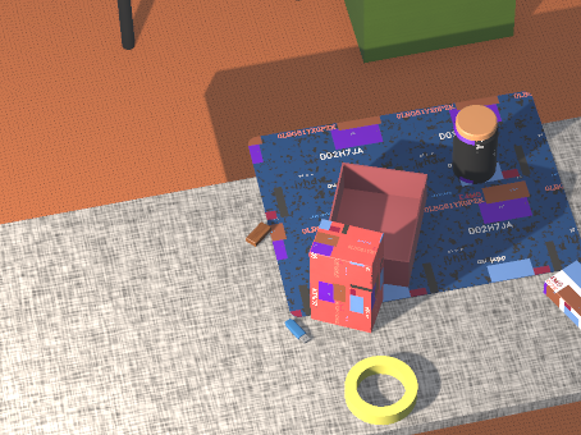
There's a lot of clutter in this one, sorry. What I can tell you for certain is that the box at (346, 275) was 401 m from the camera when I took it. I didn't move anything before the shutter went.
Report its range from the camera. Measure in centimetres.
About 401 cm, going by the photo. Is 401 m a typo?
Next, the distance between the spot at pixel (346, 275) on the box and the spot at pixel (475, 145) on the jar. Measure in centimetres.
35 cm
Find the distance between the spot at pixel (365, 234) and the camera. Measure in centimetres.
401 cm
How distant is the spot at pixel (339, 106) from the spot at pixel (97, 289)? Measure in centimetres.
140 cm
